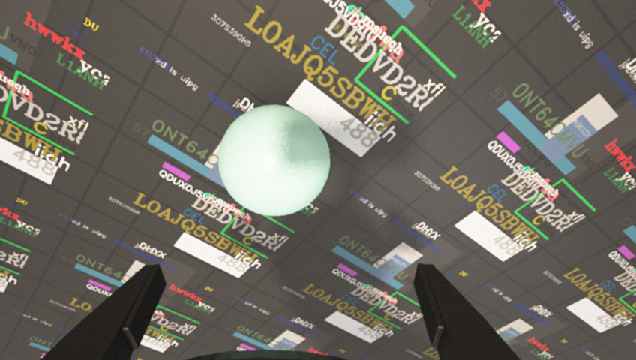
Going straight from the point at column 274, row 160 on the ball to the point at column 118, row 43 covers 13 cm.
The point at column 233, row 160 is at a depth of 19 cm.
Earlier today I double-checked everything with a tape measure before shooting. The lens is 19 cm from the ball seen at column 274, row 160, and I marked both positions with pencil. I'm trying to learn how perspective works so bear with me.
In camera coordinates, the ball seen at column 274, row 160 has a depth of 19 cm.
